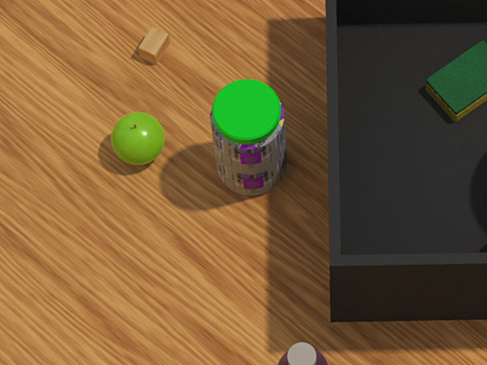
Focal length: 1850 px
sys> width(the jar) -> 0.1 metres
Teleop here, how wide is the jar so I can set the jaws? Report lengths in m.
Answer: 0.1 metres.
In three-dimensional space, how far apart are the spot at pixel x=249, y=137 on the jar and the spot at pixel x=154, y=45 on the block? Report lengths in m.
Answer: About 0.32 metres.
